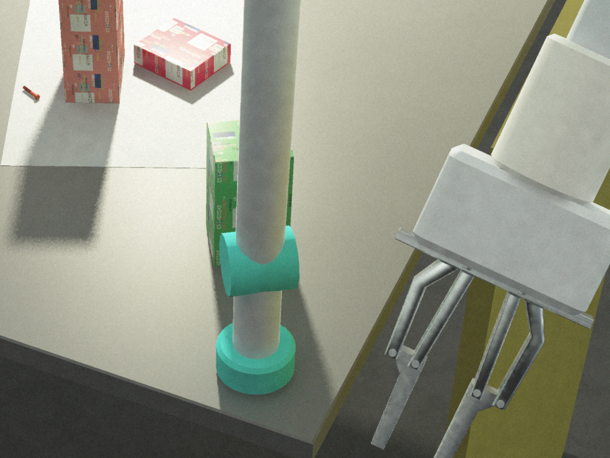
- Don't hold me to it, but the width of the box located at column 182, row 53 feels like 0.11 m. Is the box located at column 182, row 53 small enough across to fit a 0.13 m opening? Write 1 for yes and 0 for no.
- 1
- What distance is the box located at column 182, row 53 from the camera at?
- 1.81 m
